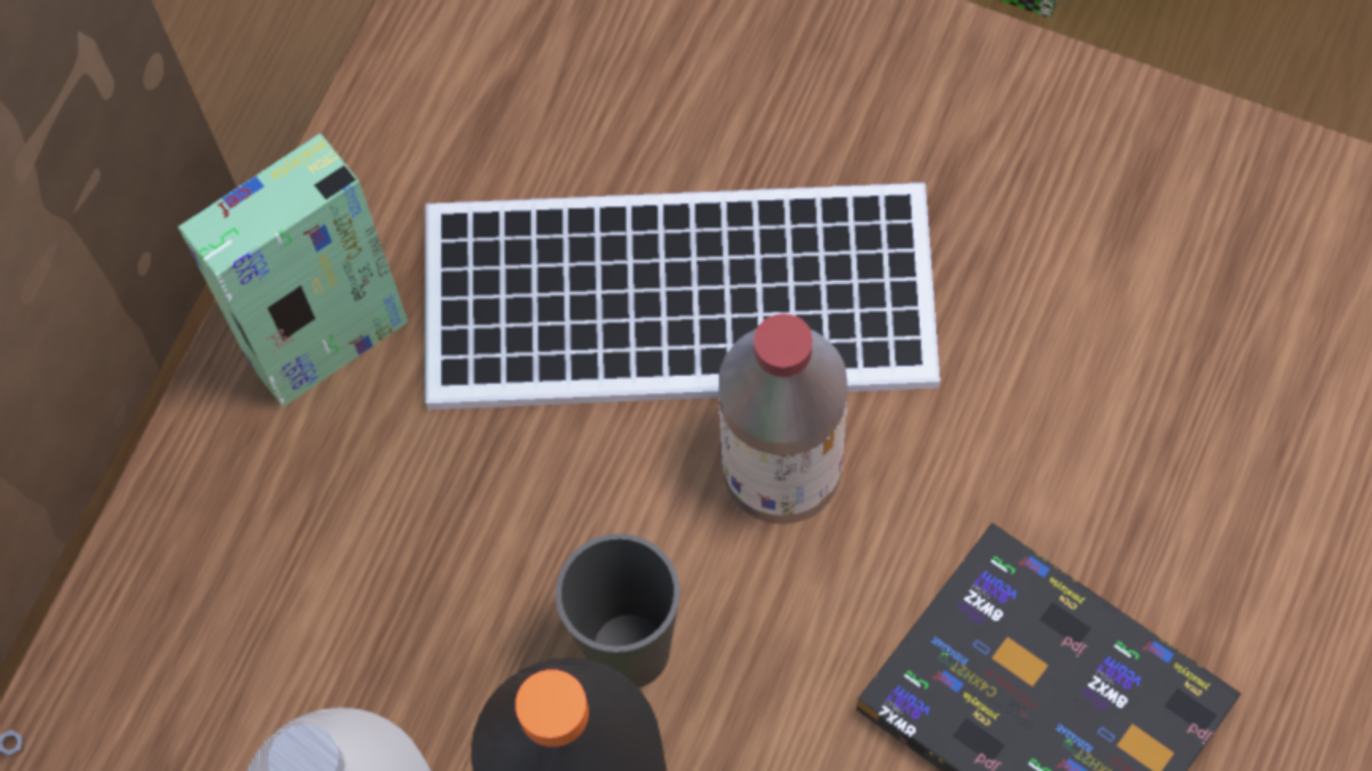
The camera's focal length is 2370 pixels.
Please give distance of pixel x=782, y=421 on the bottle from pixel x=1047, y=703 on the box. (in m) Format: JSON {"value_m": 0.22}
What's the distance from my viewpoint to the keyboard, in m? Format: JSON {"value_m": 1.4}
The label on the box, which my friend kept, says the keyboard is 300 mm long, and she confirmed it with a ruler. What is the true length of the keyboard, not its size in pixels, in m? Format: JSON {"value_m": 0.3}
